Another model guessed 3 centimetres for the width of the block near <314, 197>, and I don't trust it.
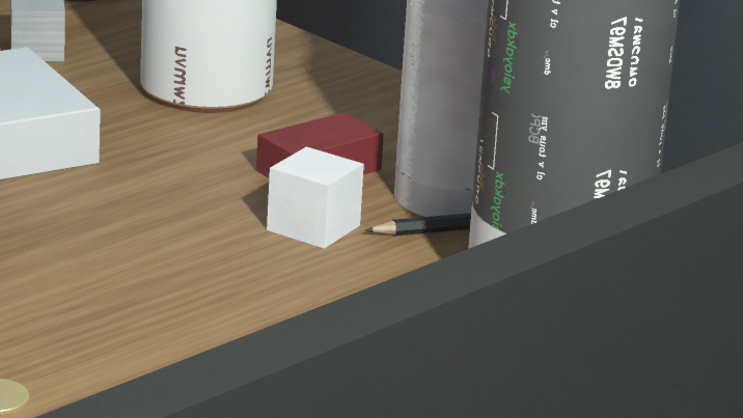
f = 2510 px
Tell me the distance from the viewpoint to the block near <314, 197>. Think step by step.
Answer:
Actual size ≈ 4.1 cm
Edge pixels: (269, 195), (360, 200)
Apparent size = √((360 - 269)² + (200 - 195)²) = 91 px
Distance = focal length · actual size / apparent size = 2510 · 4.1 / 91 = 113.1 cm
